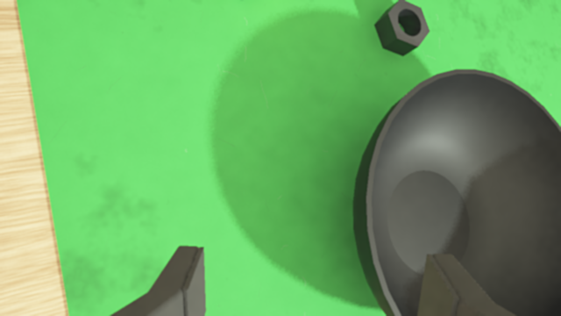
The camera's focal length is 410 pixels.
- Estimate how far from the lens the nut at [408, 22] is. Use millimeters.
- 306 mm
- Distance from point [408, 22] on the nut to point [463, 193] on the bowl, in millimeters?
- 132 mm
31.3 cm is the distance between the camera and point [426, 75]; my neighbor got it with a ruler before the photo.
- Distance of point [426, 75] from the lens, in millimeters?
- 313 mm
